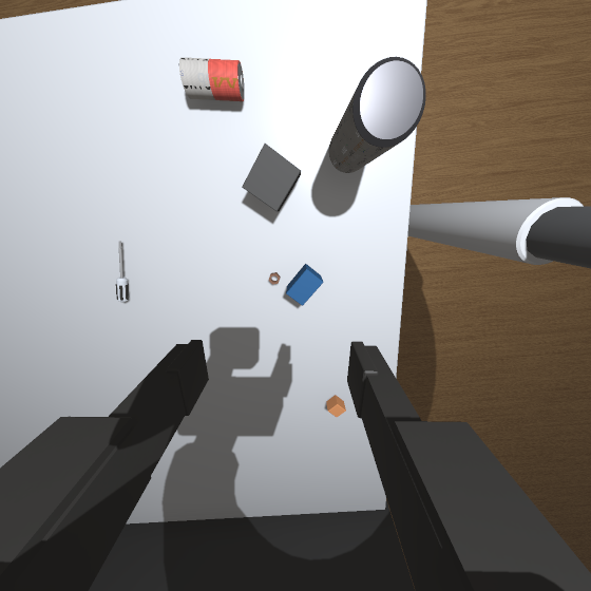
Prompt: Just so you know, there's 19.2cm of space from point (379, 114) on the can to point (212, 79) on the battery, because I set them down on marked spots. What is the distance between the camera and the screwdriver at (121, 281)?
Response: approx. 33.2cm

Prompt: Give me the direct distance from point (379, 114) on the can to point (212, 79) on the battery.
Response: 19.2cm

